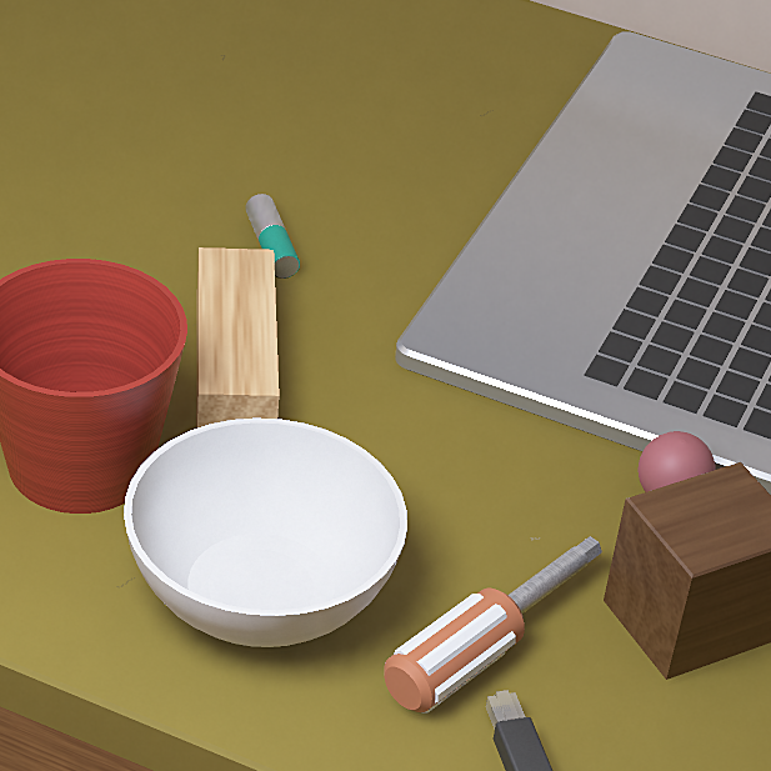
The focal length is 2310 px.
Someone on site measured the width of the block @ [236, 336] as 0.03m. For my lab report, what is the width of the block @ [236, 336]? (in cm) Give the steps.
Real size = 3.0 cm, as given
Answer: 3.0 cm
